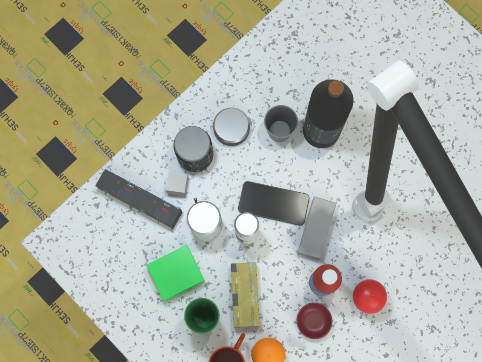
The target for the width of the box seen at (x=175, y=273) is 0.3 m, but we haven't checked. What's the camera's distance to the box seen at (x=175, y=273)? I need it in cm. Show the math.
Real size ≈ 10.0 cm
Opposite edges: (155, 283), (196, 263)
Size in pixels = sqrt((196 - 155)^2 + (283 - 263)^2) = 46 px
Focal length ≈ 780 px
Depth = focal length * real size / size in pixels = 780 * 10.0 / 46 = 169.6 cm
